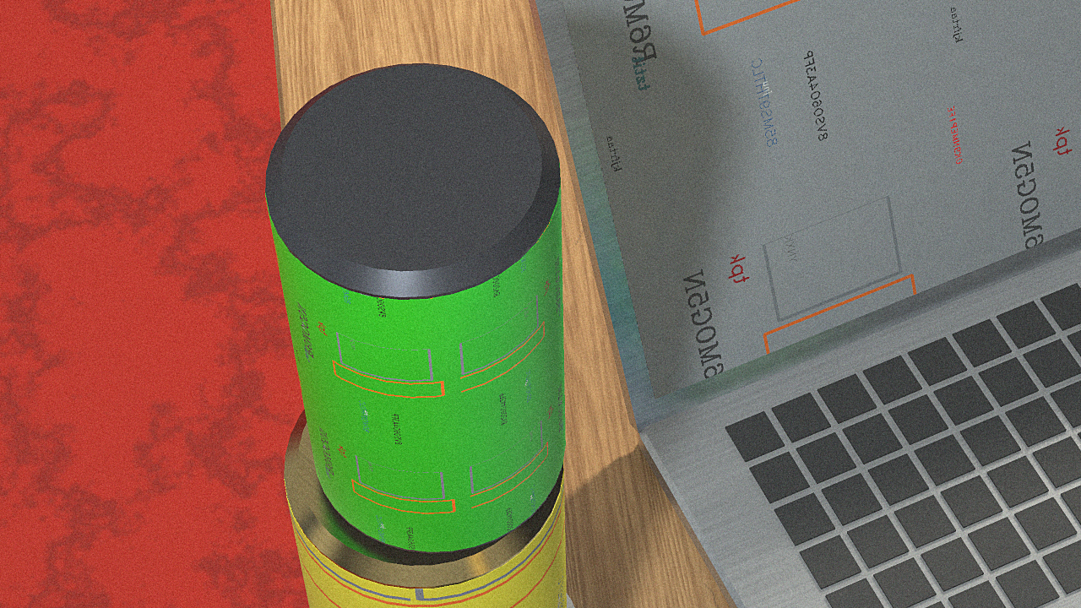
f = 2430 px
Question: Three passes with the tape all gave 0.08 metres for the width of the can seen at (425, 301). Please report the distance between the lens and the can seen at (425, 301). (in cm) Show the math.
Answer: True size = 8.0 cm (from the question)
Endpoints: (290, 333), (562, 283)
Apparent size = √((562 - 290)² + (333 - 283)²) = 277 px
Distance = focal length × true size / apparent size = 2430 × 8.0 / 277 = 70.2 cm
